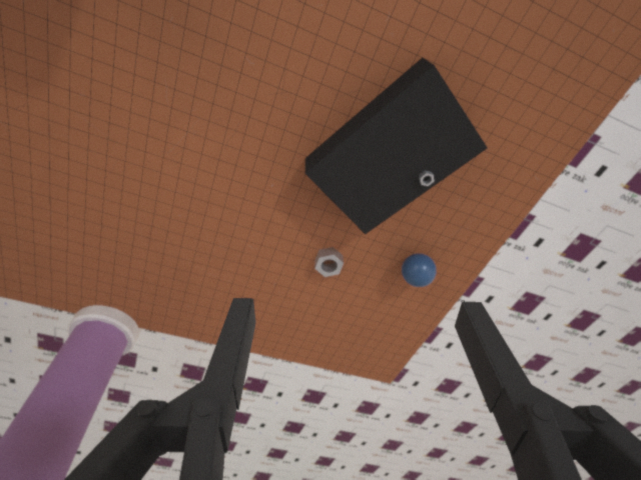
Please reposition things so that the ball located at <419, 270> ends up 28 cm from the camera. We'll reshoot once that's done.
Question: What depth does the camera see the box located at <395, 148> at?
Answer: It's about 35.7 cm away.

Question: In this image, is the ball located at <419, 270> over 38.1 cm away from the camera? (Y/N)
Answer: Y.

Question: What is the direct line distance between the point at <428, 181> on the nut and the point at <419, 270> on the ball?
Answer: Estimated: 12.3 cm.

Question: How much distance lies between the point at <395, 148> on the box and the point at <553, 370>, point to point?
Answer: Somewhere around 215.2 cm.

